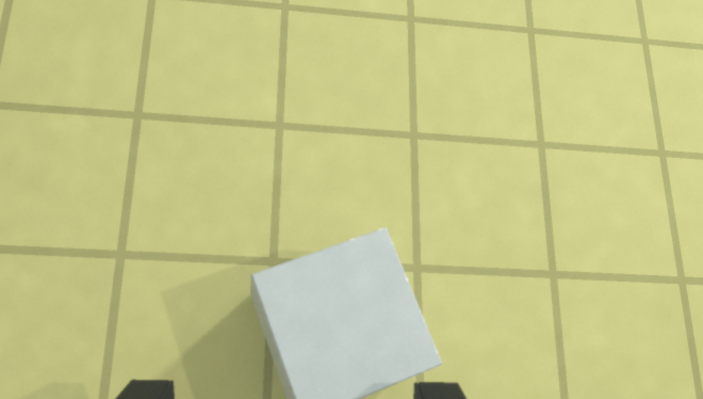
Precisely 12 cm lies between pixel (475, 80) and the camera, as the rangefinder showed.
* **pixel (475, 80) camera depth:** 12 cm.
